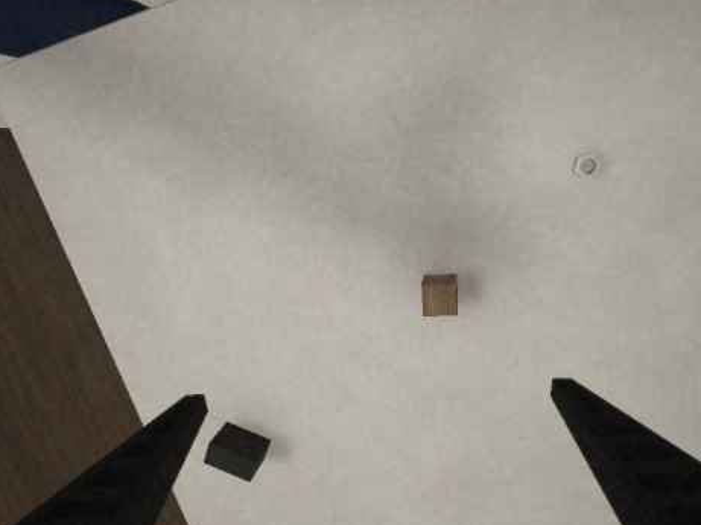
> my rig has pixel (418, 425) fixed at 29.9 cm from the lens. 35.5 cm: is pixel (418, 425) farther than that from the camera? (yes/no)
No.
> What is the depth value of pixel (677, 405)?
25.8 cm.
